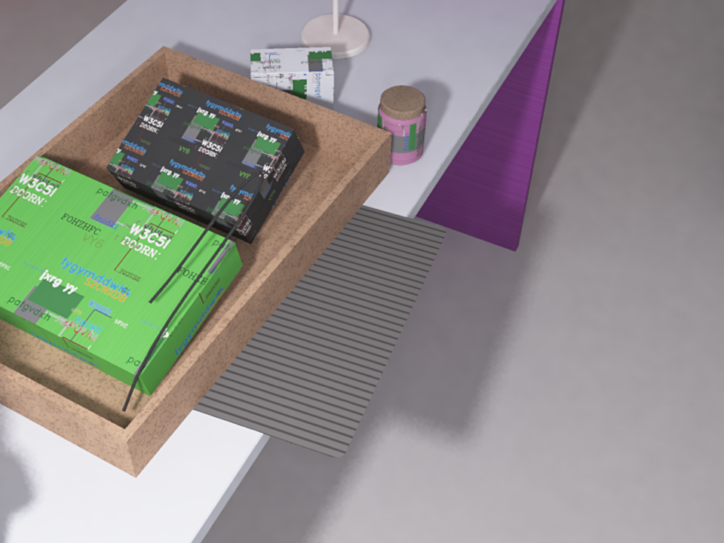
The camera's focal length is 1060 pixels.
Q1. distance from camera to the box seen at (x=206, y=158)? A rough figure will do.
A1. Looks like 143 cm.

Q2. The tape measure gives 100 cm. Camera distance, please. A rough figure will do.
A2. I'll go with the given 100 cm.

